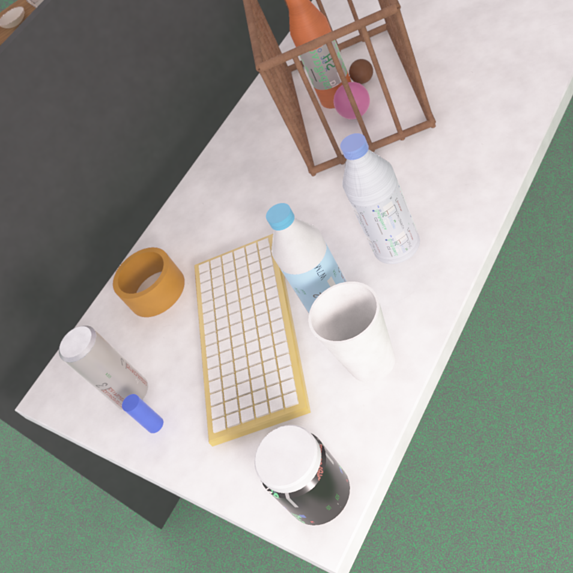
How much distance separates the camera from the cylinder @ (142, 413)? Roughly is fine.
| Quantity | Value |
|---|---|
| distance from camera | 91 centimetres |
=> You said it's 91 centimetres.
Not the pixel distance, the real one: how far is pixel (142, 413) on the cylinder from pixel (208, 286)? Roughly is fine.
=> 22 centimetres
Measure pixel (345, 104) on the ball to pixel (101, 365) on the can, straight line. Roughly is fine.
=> I get 54 centimetres.
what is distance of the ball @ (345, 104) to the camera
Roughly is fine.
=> The depth is 113 centimetres.
